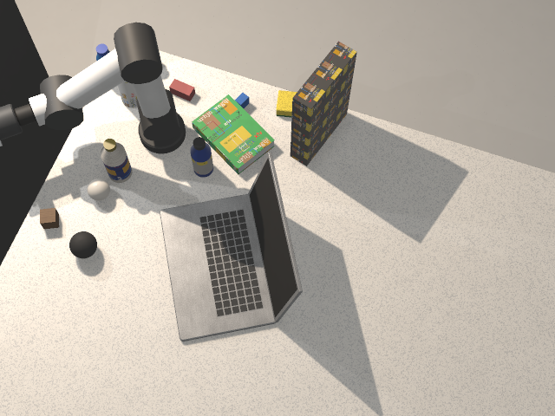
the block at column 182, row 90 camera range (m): 2.2
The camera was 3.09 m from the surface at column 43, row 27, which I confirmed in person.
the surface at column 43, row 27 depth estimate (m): 3.09
